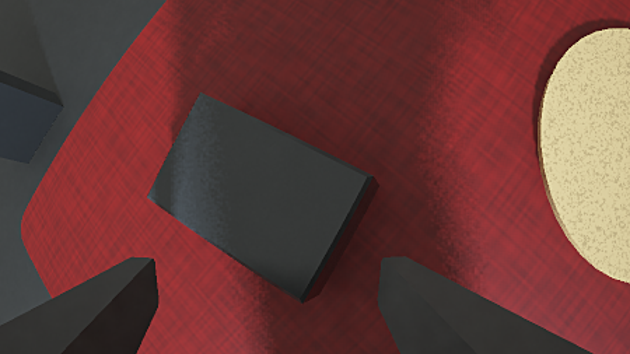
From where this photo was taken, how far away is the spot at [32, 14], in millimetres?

~1620mm

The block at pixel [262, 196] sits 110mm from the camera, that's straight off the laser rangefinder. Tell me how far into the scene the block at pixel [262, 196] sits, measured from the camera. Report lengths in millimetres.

110mm

